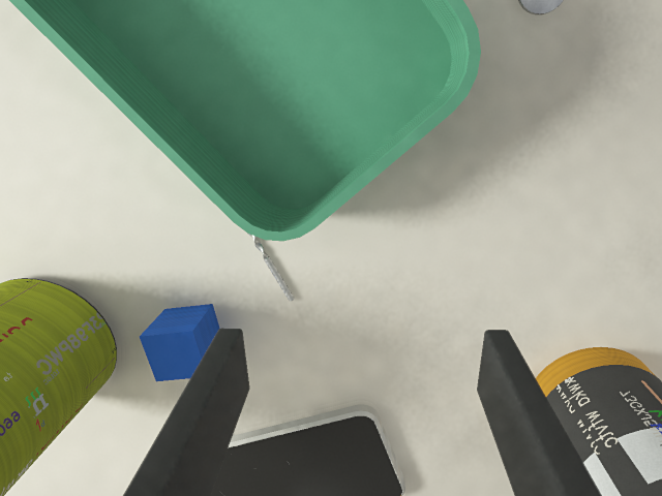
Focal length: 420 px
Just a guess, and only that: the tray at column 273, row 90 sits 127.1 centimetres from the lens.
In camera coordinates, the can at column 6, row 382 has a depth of 17.1 centimetres.
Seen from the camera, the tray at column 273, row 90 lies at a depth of 17.6 centimetres.
